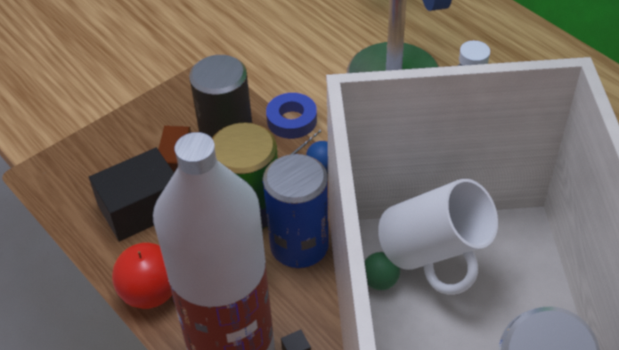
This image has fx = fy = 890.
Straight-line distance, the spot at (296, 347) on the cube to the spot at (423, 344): 132 mm.
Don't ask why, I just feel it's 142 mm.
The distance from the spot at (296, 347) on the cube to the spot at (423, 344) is 132 mm.
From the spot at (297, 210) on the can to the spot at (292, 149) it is 211 mm.
